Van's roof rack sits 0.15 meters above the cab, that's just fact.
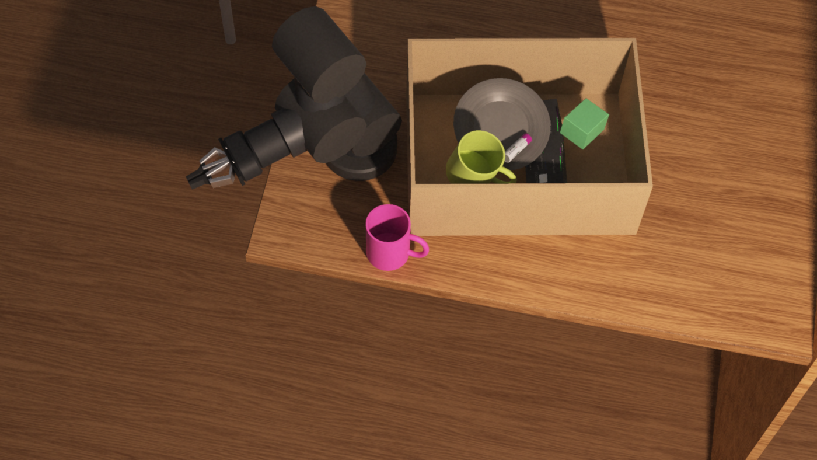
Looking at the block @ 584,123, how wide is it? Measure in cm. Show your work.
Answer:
Distance ≈ 245.0 cm
Edge pixels: (569, 112), (598, 134)
Size in pixels = √((598 − 569)² + (134 − 112)²) = 36 px
Focal length ≈ 1420 px
Physical size = distance × size in pixels ÷ focal length = 245.0 × 36 ÷ 1420 = 6.2 cm
